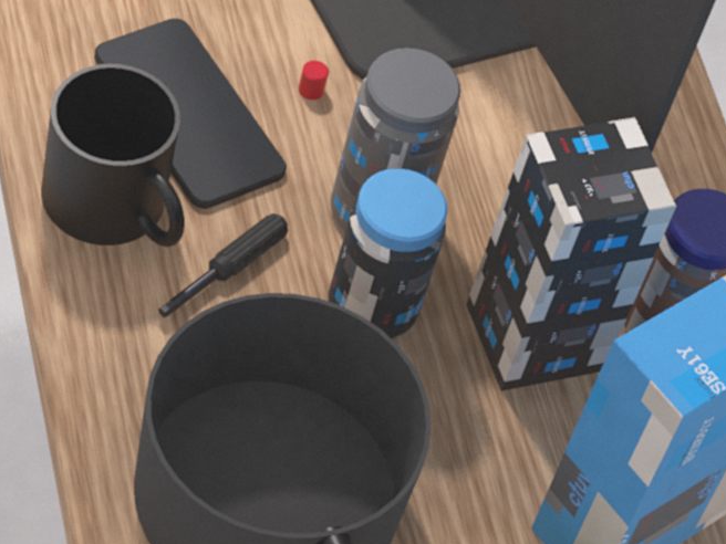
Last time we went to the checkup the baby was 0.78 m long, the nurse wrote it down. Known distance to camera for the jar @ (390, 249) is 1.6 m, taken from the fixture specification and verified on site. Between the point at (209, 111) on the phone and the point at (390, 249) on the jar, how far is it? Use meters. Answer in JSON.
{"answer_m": 0.21}
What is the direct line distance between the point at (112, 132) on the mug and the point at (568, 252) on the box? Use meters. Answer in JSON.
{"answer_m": 0.33}
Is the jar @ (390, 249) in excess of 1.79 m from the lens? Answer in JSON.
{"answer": false}
